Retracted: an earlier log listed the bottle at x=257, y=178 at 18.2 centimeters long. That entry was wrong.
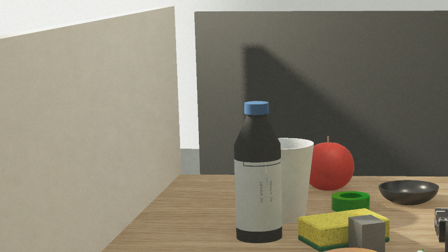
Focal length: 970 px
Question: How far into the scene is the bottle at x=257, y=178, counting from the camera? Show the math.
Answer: True size ~ 17.6 cm
Opposite edges: (256, 101), (259, 242)
Size in the image = sqrt((259 - 256)**2 + (242 - 101)**2) = 141 px
Depth = focal length * true size / size in the image = 970 * 17.6 / 141 = 121.1 cm
